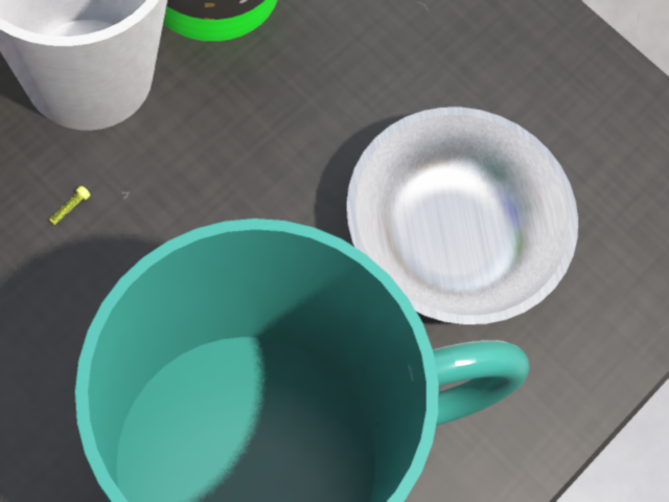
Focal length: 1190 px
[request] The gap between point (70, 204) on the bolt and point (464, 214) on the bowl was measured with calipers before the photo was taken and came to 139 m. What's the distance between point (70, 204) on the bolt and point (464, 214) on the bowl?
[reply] It looks closer to 139 mm, so I'd double-check that 139 m.
